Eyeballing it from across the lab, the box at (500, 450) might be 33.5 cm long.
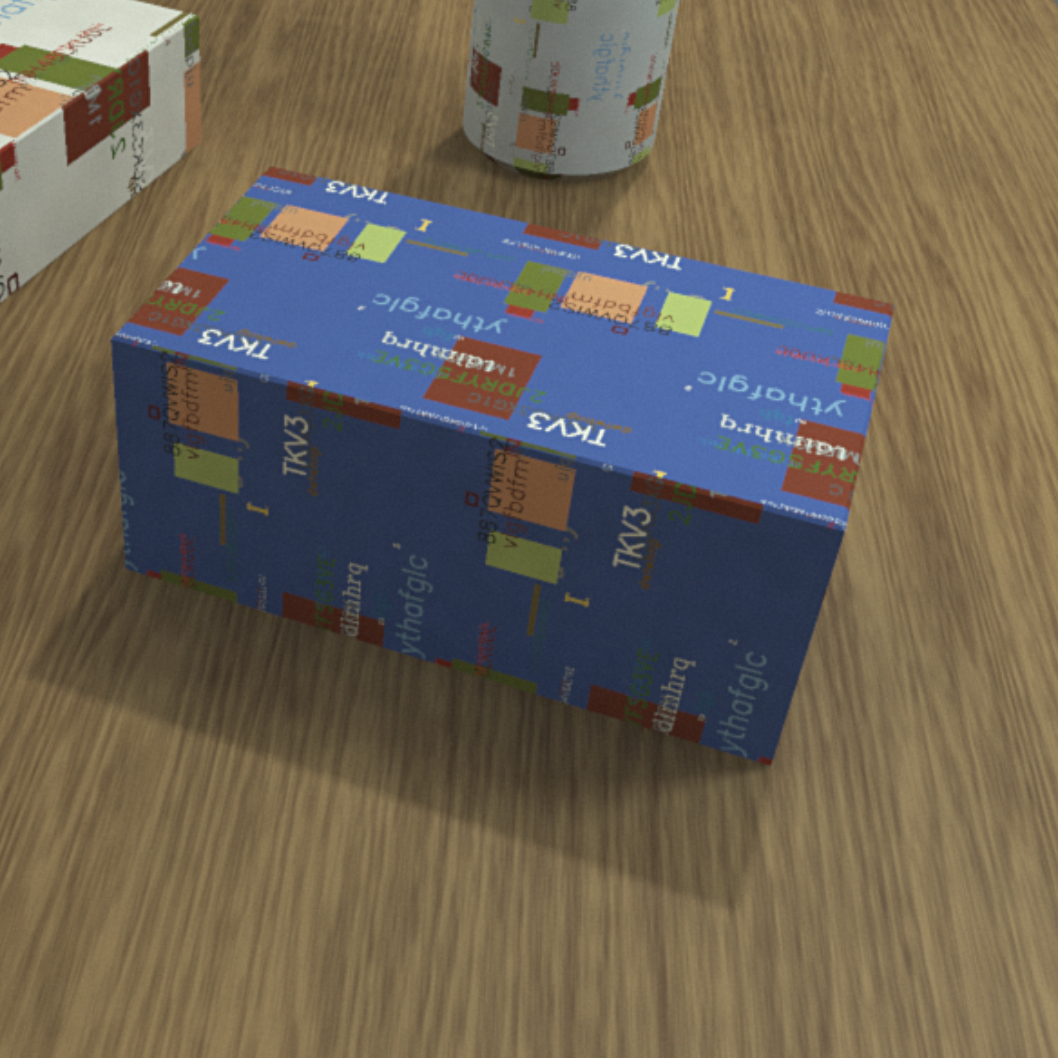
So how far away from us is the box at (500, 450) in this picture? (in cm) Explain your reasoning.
Real span ≈ 15.7 cm
Edge pixels: (112, 374), (841, 536)
Apparent span = √((841 - 112)² + (536 - 374)²) = 747 px
Focal length ≈ 1580 px
Distance from the camera = focal length · real span / apparent span = 1580 · 15.7 / 747 = 33.2 cm
